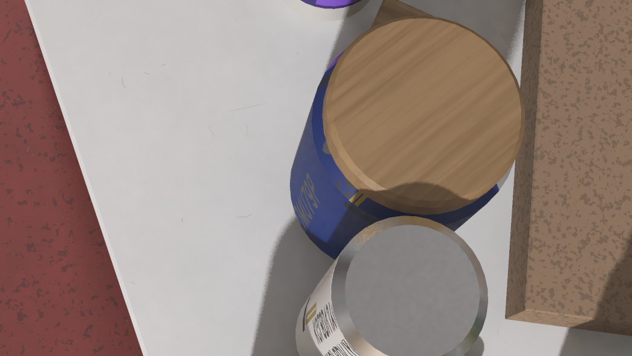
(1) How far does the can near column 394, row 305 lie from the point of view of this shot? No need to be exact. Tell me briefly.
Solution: Maybe 13 inches.
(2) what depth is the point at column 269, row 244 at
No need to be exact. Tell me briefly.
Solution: It's about 18 inches away.
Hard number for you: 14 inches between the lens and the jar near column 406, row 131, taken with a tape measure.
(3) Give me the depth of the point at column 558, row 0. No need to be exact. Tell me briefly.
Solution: 19 inches from the camera.
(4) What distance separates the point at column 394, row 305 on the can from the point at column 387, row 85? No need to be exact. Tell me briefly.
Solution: 3 inches
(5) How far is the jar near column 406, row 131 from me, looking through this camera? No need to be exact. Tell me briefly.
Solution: 14 inches, as you mentioned.
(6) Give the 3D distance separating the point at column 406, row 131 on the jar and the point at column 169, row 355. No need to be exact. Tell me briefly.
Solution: Straight line: 6 inches.
